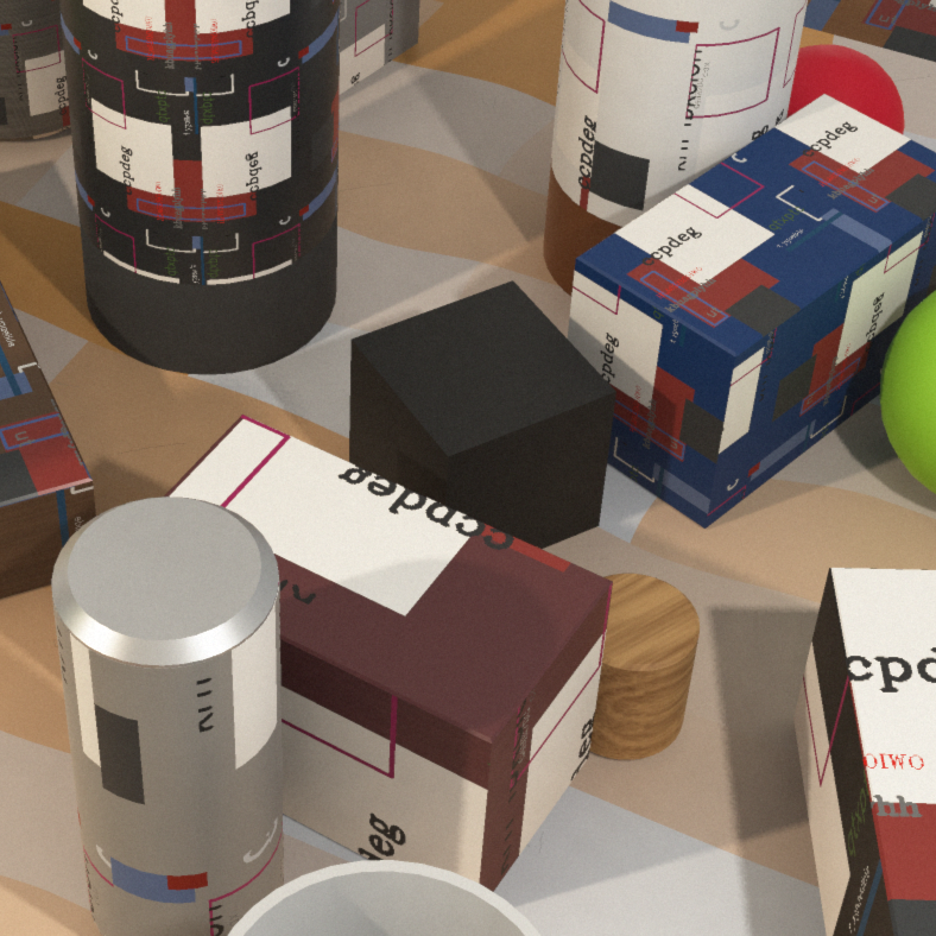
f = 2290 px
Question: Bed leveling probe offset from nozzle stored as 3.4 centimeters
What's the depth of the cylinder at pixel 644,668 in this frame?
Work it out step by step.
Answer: Physical span ~ 5.2 cm
Endpoints: (638, 758), (654, 577)
Span in pixels = sqrt((654 - 638)**2 + (758 - 577)**2) = 182 px
Depth = focal length * physical span / span in pixels = 2290 * 5.2 / 182 = 65.4 cm
